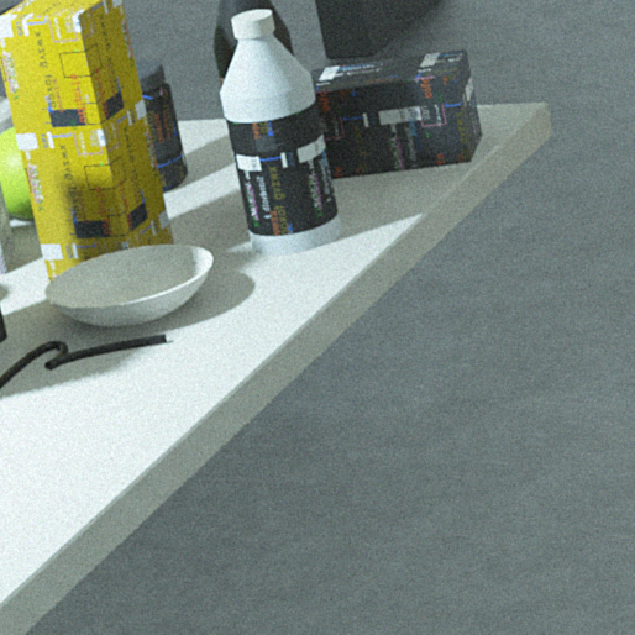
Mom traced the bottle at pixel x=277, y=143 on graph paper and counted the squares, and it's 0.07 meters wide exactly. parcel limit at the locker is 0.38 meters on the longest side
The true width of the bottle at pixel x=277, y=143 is 0.07 meters.
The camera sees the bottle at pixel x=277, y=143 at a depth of 2.83 meters.
